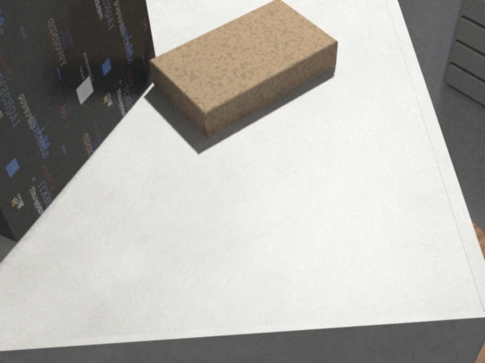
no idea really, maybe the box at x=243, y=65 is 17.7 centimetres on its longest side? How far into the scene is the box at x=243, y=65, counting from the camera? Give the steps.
Real size ≈ 11.4 cm
Edge pixels: (171, 103), (313, 23)
Apparent size = √((313 − 171)² + (103 − 23)²) = 163 px
Focal length ≈ 670 px
Distance from the camera = focal length × real size ÷ apparent size = 670 × 11.4 ÷ 163 = 46.9 cm
